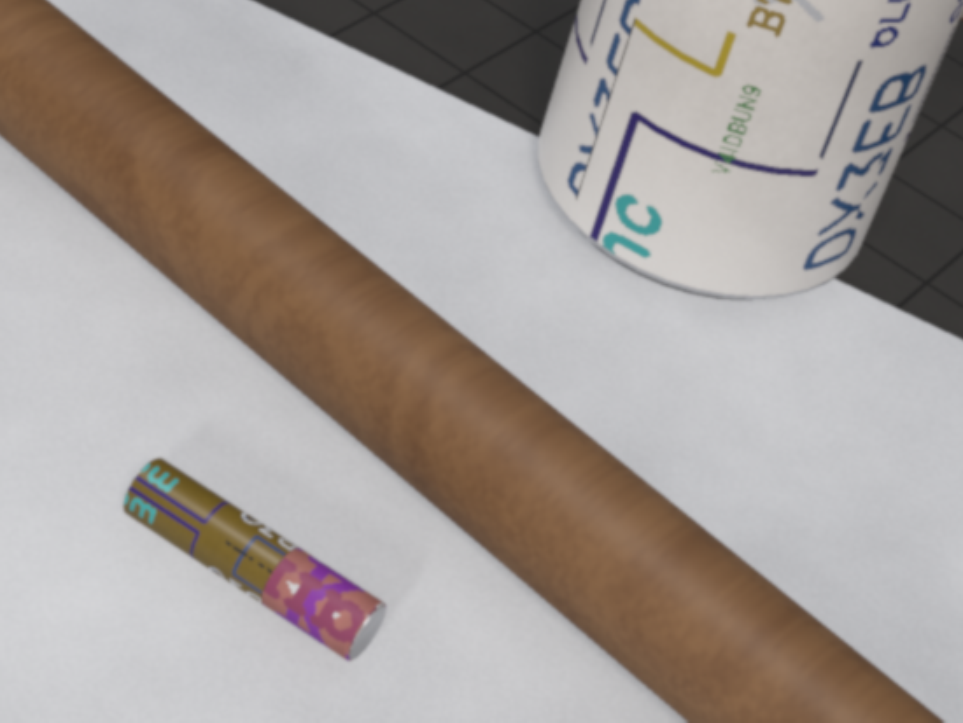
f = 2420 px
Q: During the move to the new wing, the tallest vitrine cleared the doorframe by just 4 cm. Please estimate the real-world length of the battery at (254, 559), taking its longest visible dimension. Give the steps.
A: Depth: about 37.3 cm
Edges: (133, 478), (374, 637)
Span in the image = sqrt((374 - 133)^2 + (637 - 478)^2) = 289 px
Real span = depth * span in the image / focal length = 37.3 * 289 / 2420 = 4.5 cm
